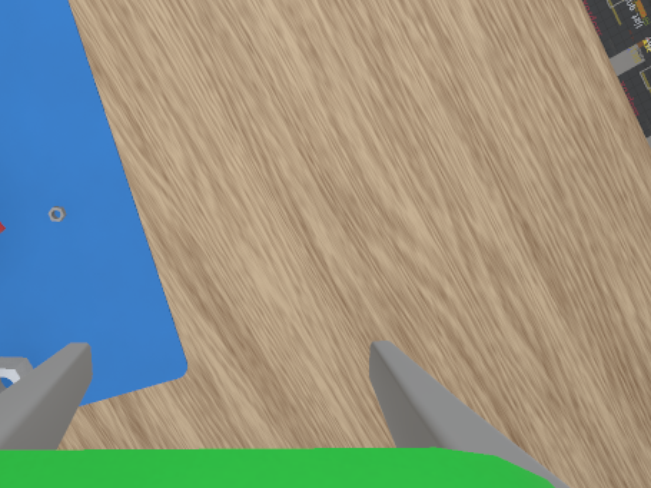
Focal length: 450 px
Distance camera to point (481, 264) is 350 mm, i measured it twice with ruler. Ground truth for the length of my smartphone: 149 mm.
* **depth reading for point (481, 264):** 350 mm
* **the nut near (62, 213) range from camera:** 284 mm
